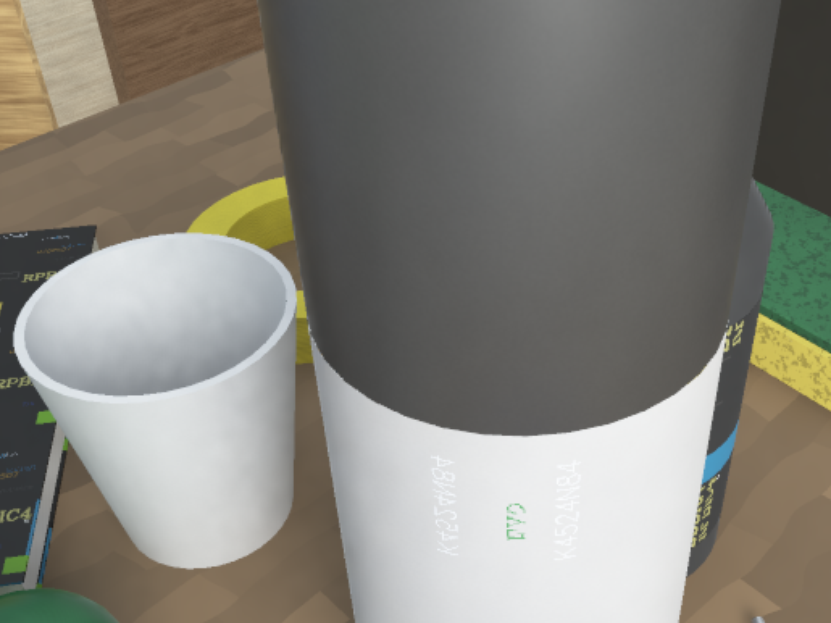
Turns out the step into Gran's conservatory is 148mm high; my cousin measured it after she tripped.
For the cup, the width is 77mm.
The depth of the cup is 376mm.
